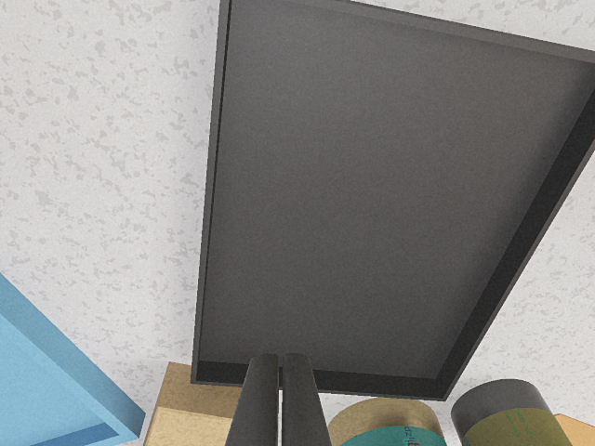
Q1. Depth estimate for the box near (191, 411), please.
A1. About 162 mm.

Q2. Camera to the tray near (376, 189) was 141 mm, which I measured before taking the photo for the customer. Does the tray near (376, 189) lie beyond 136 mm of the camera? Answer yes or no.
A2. Yes.

